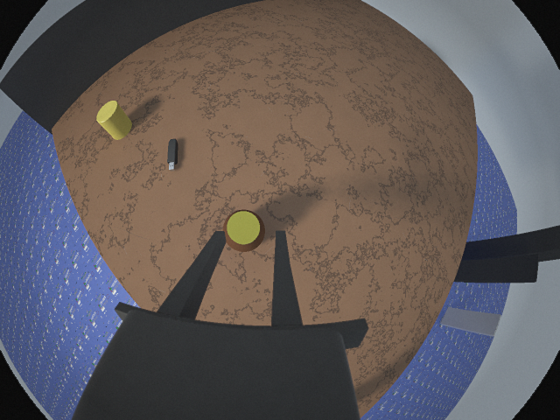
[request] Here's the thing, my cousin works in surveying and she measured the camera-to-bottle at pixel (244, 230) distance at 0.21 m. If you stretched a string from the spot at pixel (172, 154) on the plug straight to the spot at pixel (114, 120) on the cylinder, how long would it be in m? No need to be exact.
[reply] 0.16 m
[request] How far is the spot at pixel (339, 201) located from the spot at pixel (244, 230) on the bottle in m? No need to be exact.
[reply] 0.22 m
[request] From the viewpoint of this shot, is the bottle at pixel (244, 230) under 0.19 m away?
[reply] No
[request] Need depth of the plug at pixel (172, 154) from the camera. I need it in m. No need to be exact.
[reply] 0.31 m
